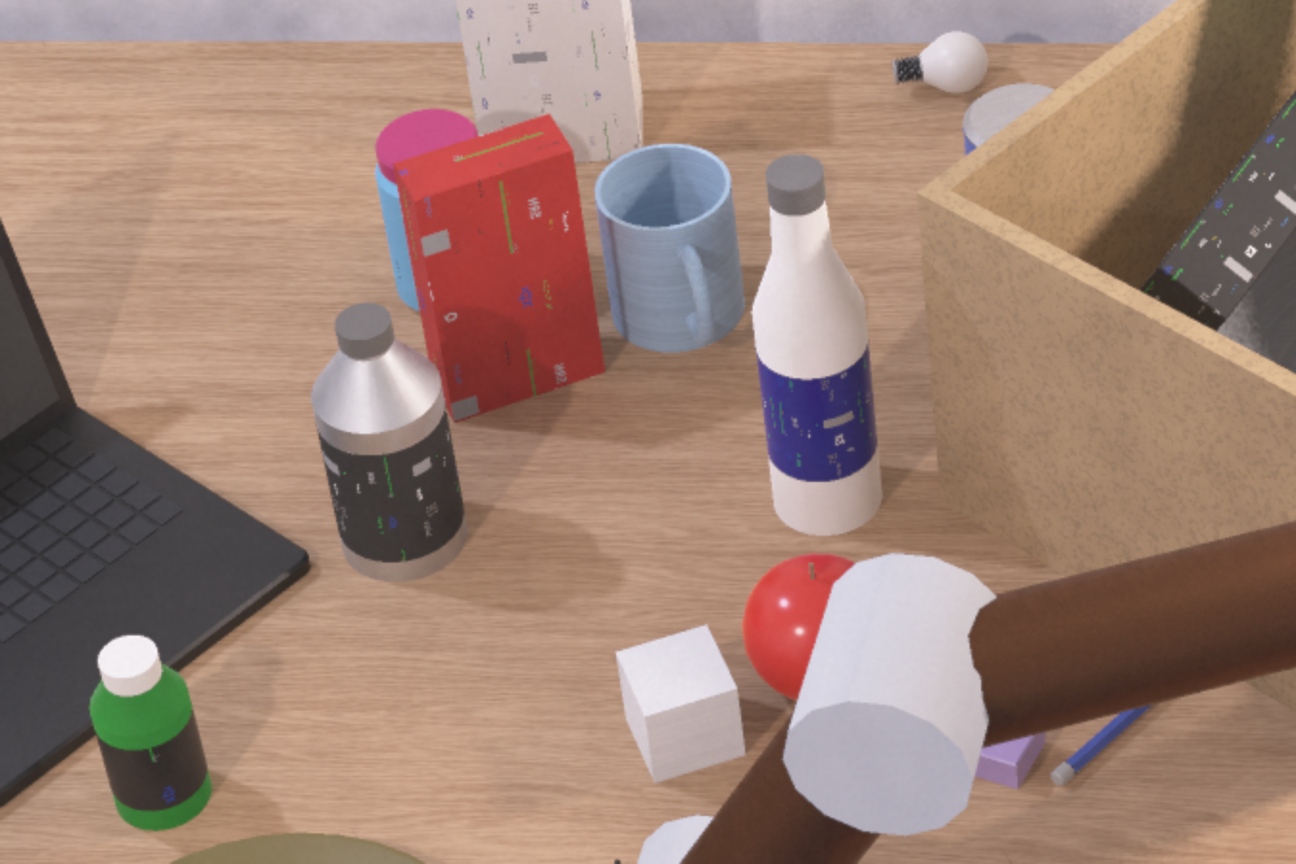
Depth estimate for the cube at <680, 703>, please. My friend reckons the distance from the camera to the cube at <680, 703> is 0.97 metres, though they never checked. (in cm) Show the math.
Physical size: about 5.8 cm
Edges: (629, 719), (733, 687)
Size in pixels = sqrt((733 - 629)^2 + (719 - 687)^2) = 109 px
Focal length: about 4170 px
Depth = focal length * physical size / size in pixels = 4170 * 5.8 / 109 = 221.9 cm
